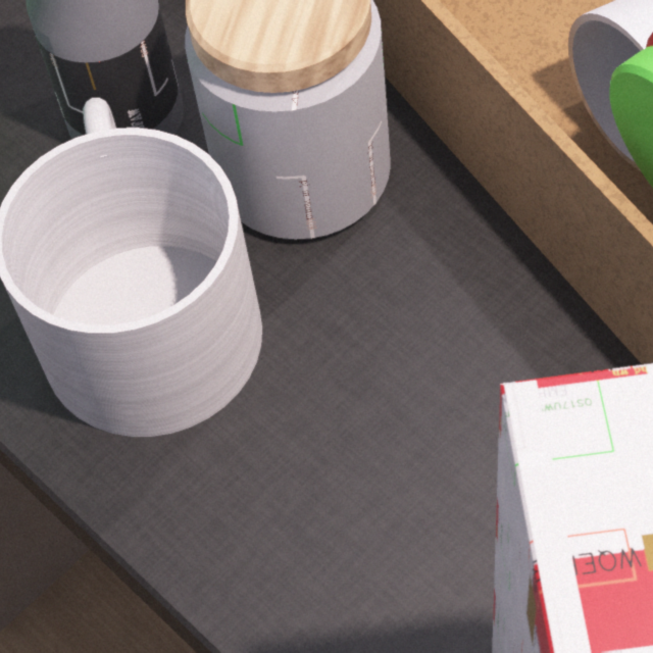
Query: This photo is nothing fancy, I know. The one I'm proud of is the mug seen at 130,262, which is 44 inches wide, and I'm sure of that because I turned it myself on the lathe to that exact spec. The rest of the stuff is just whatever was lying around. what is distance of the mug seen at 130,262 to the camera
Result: 25.7 inches
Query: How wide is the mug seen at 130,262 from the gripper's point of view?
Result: It looks closer to 3.3 inches, so I'd double-check that 44 inches.
